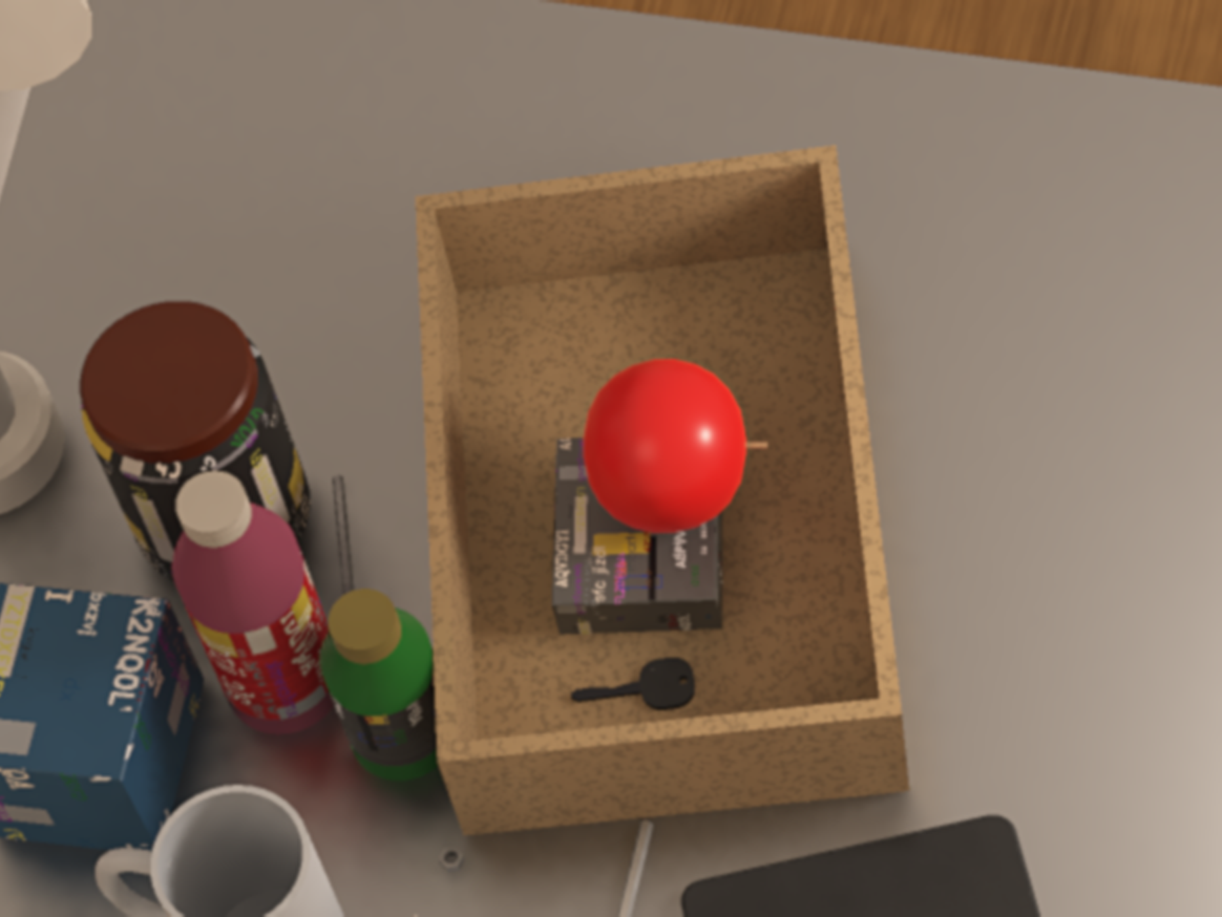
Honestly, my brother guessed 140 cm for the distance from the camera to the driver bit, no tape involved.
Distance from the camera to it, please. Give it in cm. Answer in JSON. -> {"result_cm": 170}
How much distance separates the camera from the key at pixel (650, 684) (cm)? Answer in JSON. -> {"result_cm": 163}
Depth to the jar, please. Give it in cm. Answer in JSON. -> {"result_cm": 160}
